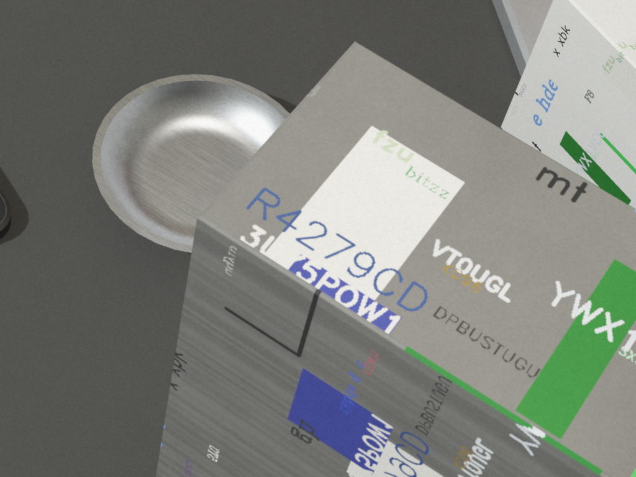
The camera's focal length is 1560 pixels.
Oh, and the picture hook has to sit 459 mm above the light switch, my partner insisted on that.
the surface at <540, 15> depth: 633 mm.
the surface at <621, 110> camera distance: 538 mm.
